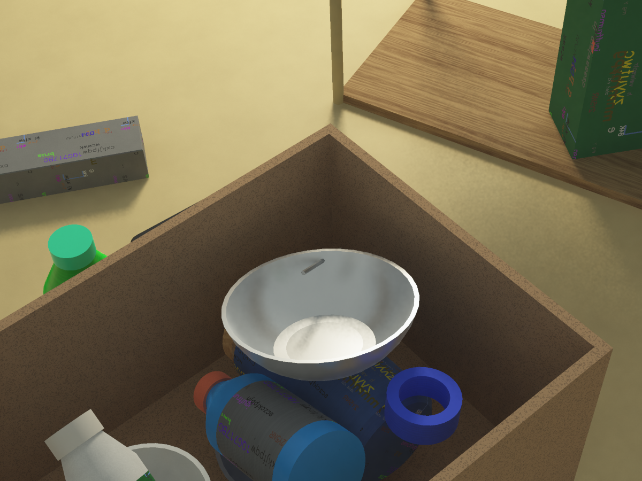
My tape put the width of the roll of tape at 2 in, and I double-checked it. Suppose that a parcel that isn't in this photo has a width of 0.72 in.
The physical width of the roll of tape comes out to 2 in.
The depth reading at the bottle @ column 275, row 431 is 28 in.
